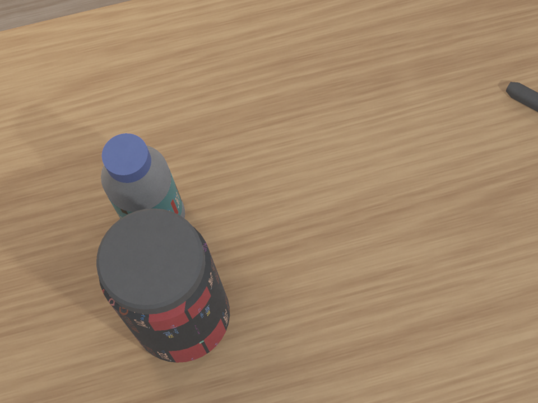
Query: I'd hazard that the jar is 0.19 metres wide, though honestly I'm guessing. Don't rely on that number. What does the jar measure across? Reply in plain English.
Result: The width of the jar is 0.067 metres.
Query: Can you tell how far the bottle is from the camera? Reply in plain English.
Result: Measured from the camera, the bottle is 0.681 metres away.
